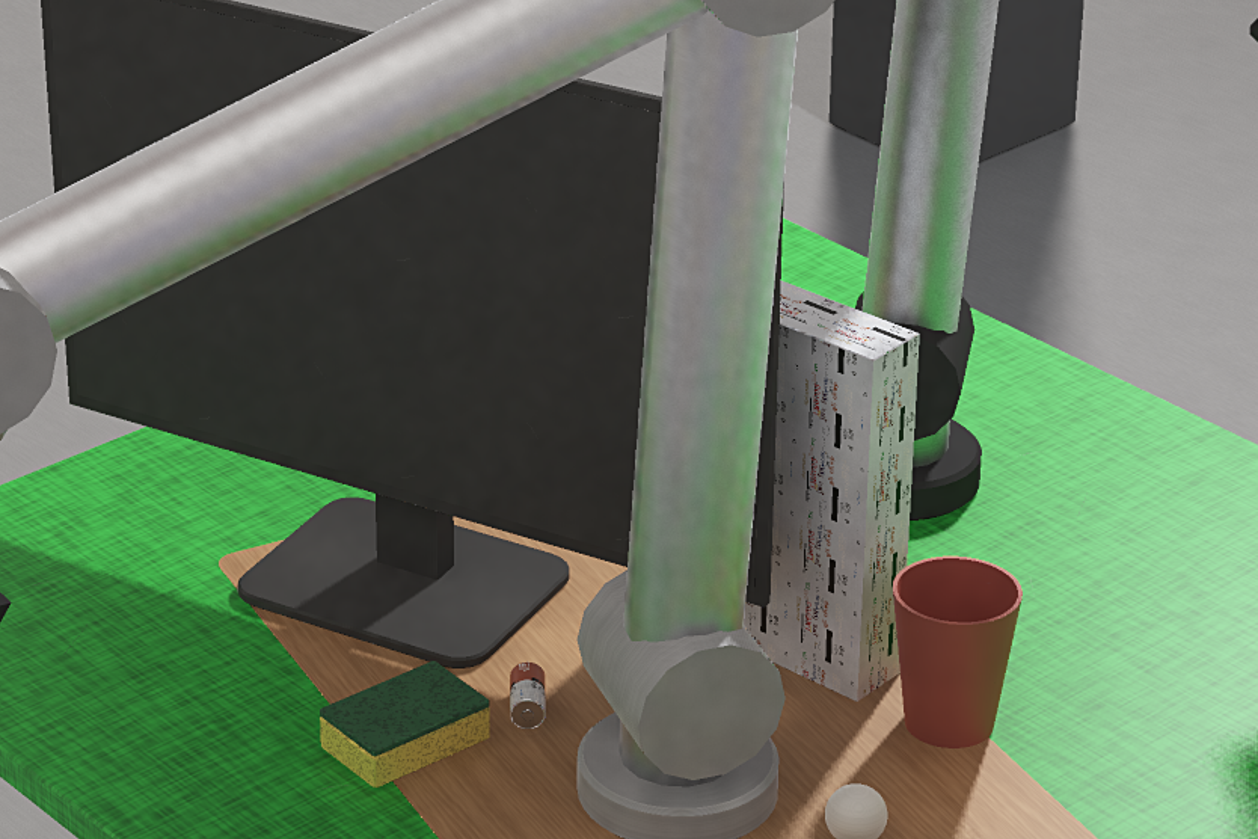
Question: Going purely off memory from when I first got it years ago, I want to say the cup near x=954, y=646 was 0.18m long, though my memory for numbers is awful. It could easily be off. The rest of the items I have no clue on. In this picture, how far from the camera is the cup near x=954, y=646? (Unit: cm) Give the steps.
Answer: True size ~ 13.6 cm
Edge pixels: (957, 557), (957, 747)
Size in the image = 747 - 557 = 190 px
Focal length ~ 3760 px
Distance from the camera = focal length * true size / size in the image = 3760 * 13.6 / 190 = 269.1 cm
